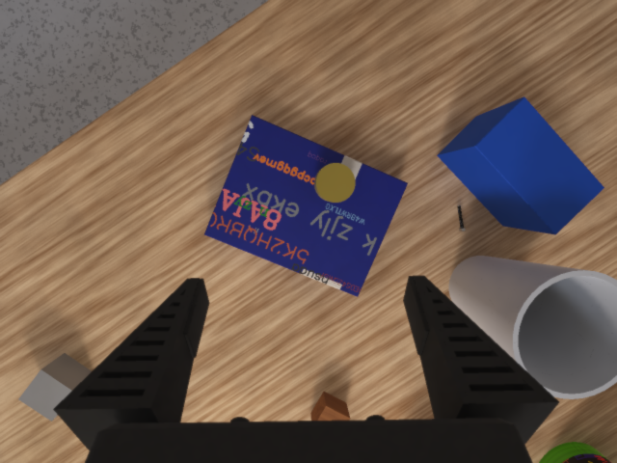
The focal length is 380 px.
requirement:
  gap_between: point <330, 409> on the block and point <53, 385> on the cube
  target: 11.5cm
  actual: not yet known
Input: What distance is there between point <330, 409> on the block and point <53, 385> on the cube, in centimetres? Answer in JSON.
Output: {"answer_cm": 20.5}
